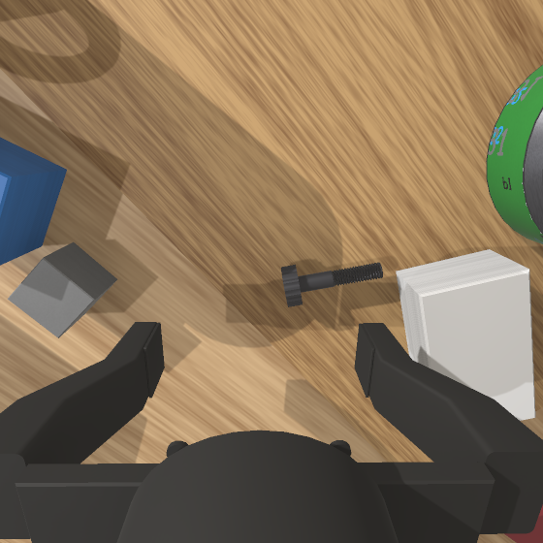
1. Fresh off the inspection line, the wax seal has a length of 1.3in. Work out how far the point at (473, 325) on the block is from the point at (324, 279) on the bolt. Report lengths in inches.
2.6
